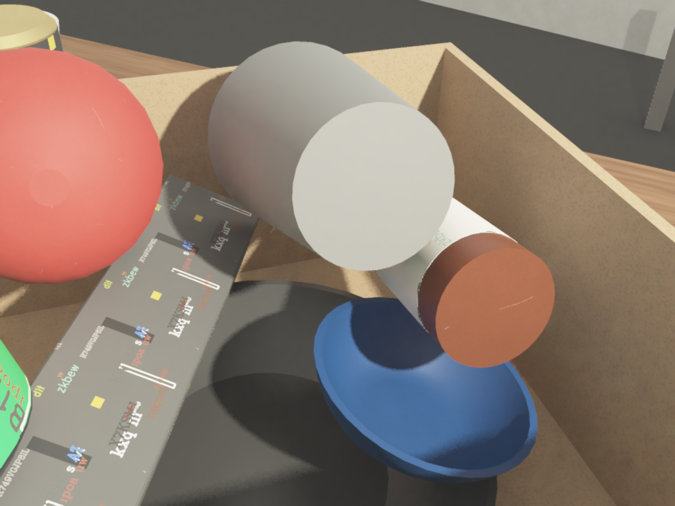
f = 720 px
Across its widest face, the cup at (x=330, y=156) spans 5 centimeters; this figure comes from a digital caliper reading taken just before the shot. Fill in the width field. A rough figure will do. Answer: 5 centimeters
